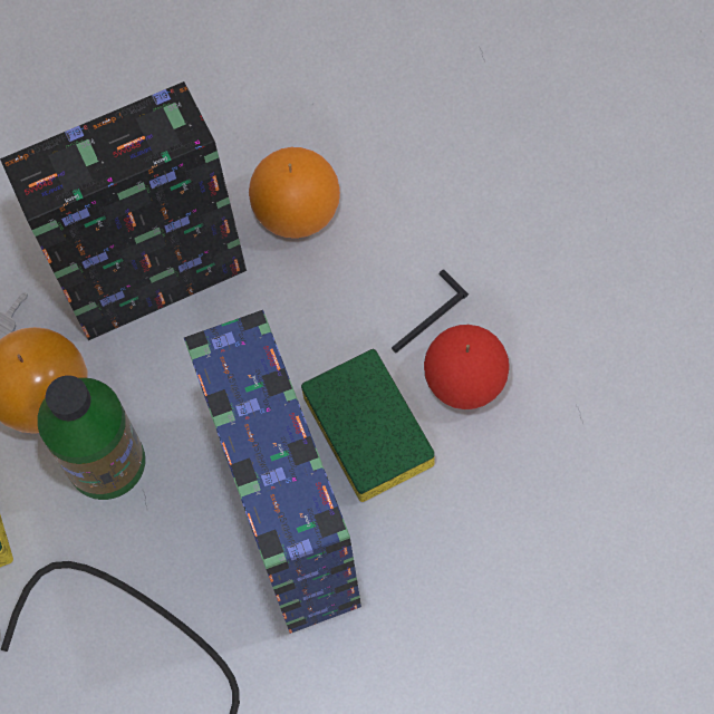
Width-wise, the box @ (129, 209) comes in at 0.143 m.
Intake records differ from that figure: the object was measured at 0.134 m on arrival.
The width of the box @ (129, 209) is 0.134 m.
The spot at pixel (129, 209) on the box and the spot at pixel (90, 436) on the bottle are 0.158 m apart.
